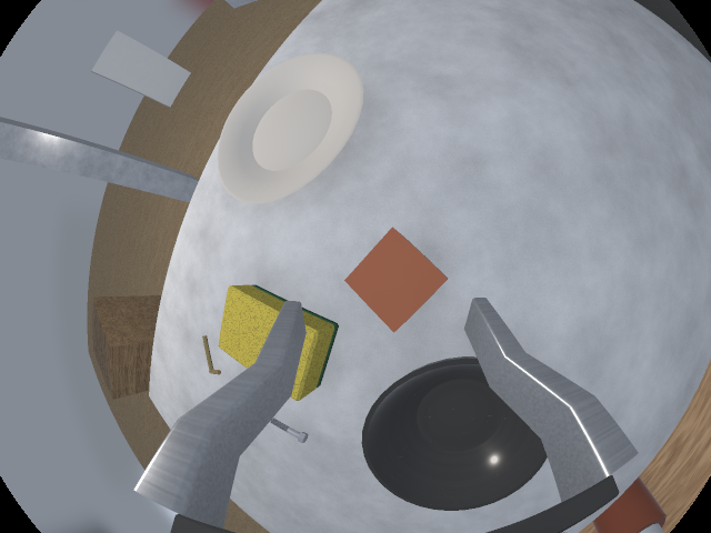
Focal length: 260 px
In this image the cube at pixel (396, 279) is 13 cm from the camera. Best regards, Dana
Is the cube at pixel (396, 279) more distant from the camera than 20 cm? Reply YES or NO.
NO.

